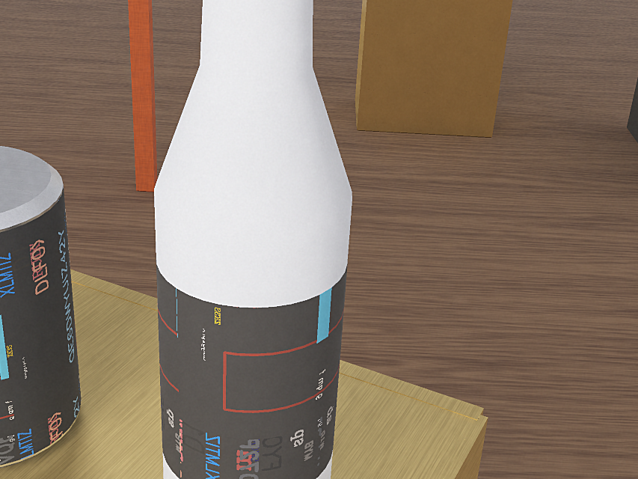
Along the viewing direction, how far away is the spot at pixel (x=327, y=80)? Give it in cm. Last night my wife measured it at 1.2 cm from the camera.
1.2 cm can't be right. It looks like about 333.3 cm.
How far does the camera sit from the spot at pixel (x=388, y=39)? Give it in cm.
Its depth is about 280.1 cm.
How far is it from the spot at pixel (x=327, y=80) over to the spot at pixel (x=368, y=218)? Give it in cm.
They're about 103.5 cm apart.
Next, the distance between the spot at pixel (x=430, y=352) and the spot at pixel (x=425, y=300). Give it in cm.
Close to 19.5 cm.
